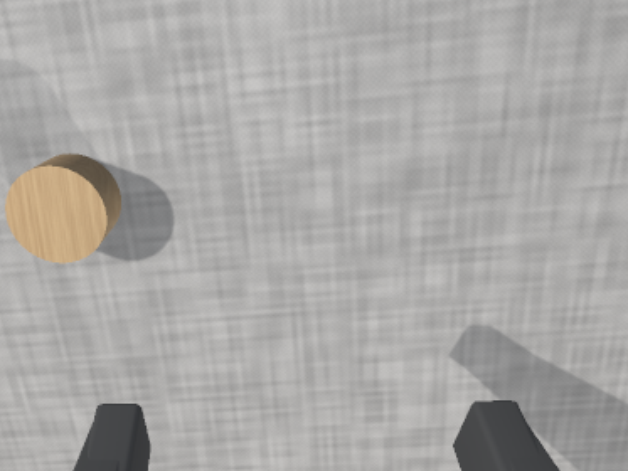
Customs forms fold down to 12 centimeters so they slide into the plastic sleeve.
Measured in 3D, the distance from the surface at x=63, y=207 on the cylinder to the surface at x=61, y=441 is 13.7 centimeters.
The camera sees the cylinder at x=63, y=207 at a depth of 18.6 centimeters.
